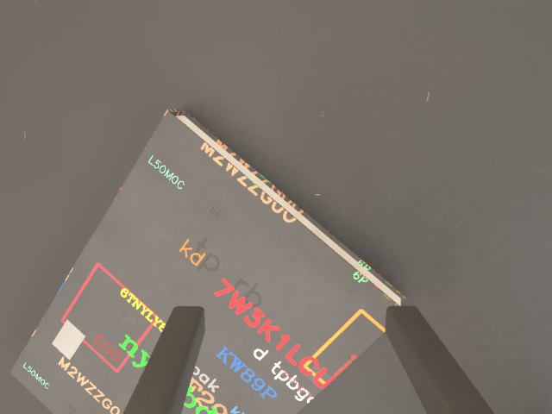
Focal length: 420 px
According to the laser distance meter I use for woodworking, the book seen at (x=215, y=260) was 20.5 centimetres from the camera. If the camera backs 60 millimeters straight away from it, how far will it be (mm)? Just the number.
265

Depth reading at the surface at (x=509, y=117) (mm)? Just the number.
168

